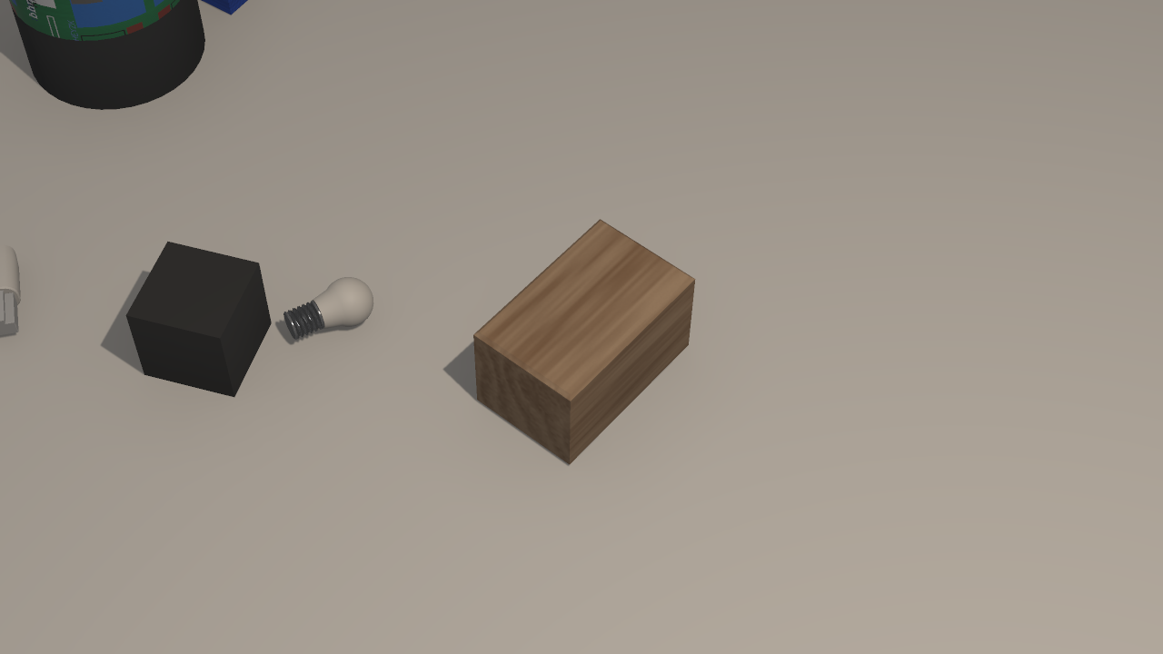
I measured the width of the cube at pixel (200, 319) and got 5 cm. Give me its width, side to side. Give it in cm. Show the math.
True size ≈ 5.0 cm (as stated)
No estimate is needed, so the answer is 5.0 cm.
